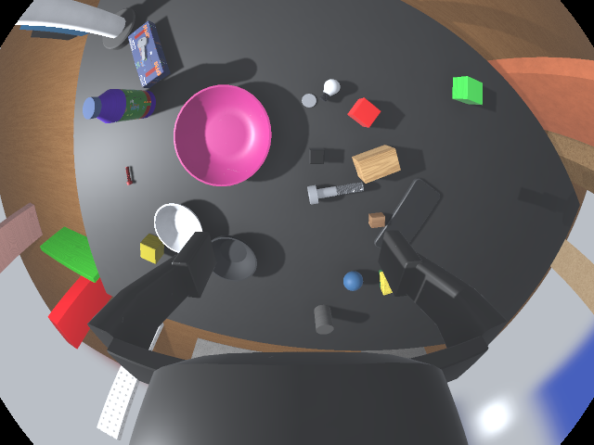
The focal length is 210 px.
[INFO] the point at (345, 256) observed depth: 0.428 m
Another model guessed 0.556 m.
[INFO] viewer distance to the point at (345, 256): 0.428 m
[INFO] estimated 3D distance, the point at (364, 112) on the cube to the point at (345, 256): 0.277 m
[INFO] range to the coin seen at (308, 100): 0.29 m
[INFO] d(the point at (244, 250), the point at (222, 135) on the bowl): 0.22 m
